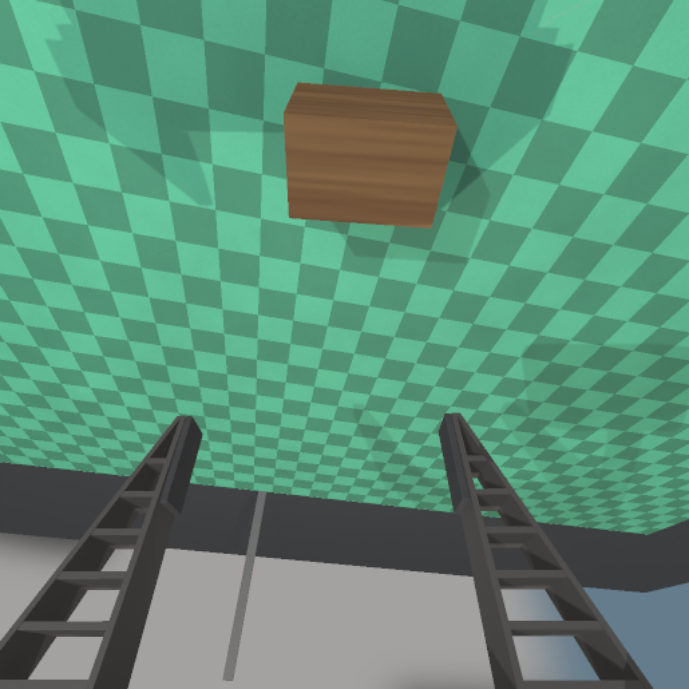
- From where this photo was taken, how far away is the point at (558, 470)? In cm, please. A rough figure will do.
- 33 cm from the camera.
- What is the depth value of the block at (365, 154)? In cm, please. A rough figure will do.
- Approximately 11 cm.
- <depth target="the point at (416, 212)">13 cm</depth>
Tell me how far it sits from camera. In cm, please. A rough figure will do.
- Using the given value, 13 cm.
